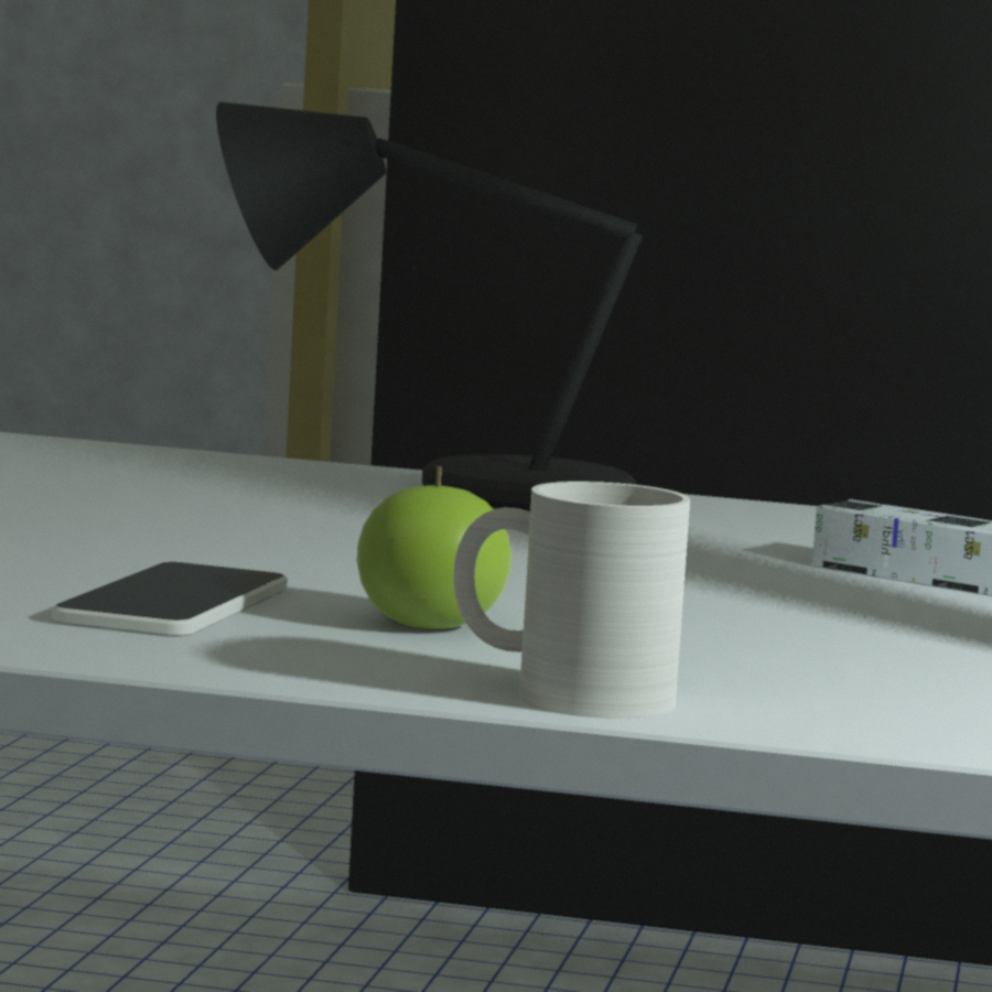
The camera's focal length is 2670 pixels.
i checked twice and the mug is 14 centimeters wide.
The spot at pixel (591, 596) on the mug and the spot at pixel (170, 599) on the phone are 35.1 centimeters apart.
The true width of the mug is 14 centimeters.
